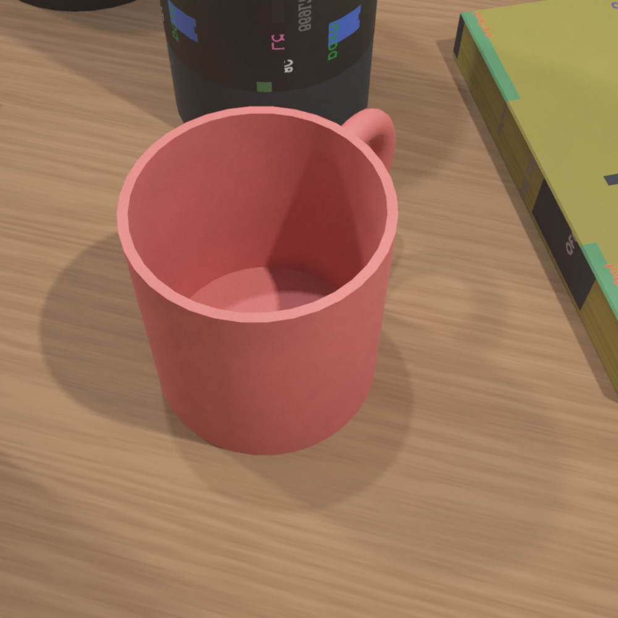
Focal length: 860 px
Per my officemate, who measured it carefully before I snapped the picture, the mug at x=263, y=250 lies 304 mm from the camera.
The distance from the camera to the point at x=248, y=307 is 302 mm.
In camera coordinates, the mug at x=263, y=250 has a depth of 304 mm.
